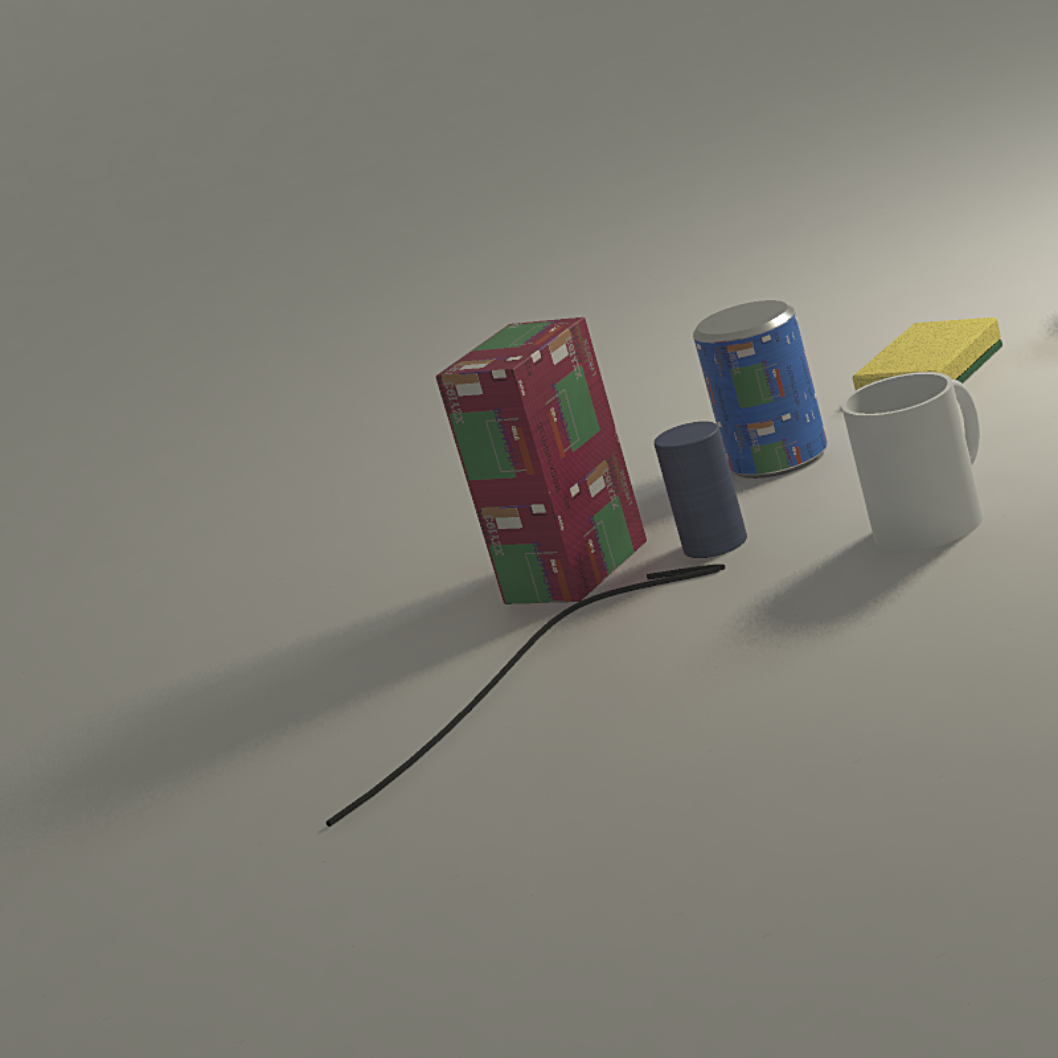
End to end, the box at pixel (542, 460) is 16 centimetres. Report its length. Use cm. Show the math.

True size: about 16.0 cm (given)
Answer: 16.0 cm
